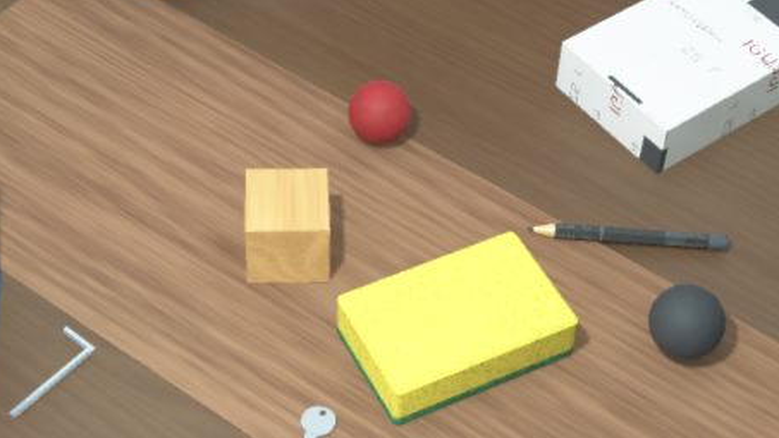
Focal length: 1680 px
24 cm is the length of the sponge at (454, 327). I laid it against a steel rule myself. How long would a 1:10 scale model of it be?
It works out to 2.4 cm.
